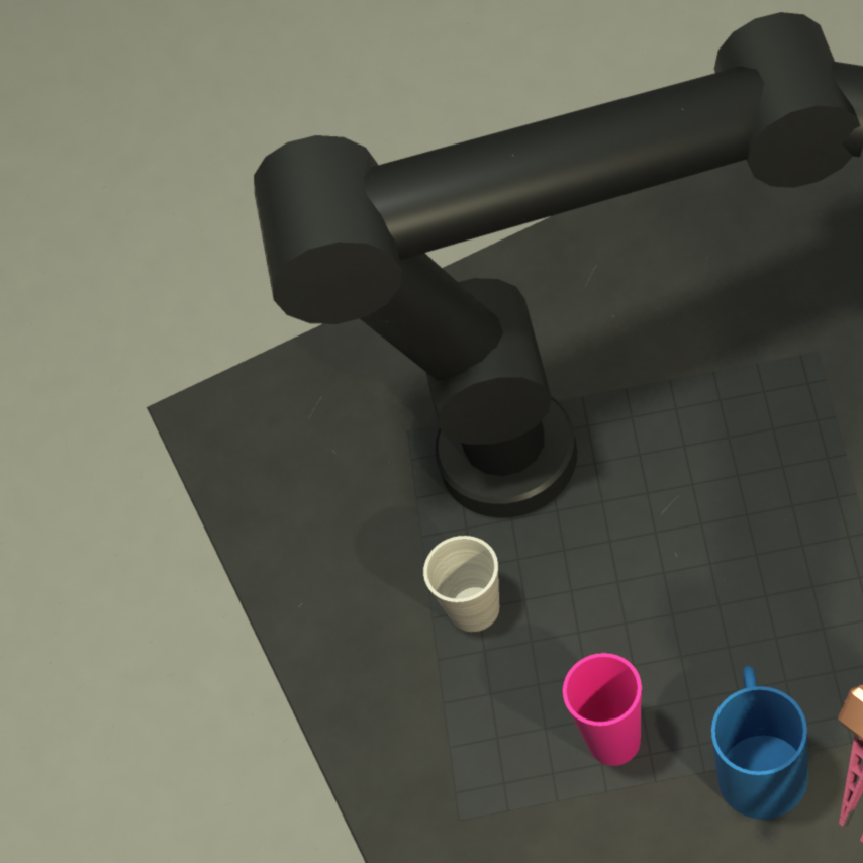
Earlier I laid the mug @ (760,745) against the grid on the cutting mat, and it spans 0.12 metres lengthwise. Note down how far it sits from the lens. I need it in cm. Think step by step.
Physical size = 12.0 cm (your figure)
Opposite edges: (757, 687), (762, 818)
Apparent size = sqrt((762 - 757)^2 + (818 - 687)^2) = 131 px
Focal length: about 2010 px
Distance = focal length * physical size / apparent size = 2010 * 12.0 / 131 = 184.1 cm
